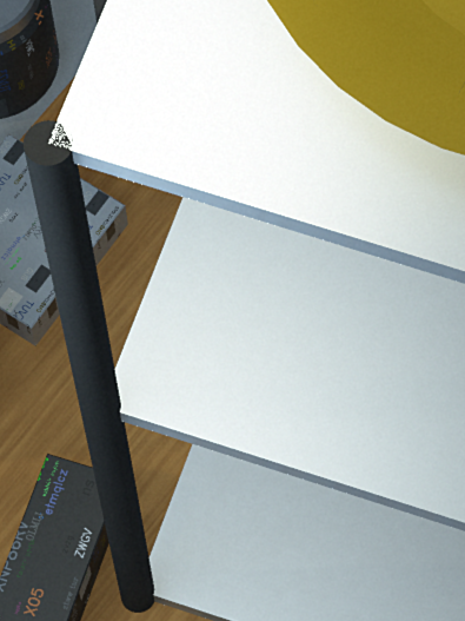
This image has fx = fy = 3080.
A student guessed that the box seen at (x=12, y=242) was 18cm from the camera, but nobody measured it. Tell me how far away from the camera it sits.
About 169.7cm from the camera.

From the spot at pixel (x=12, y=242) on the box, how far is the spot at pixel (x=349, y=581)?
It's about 26.5cm.

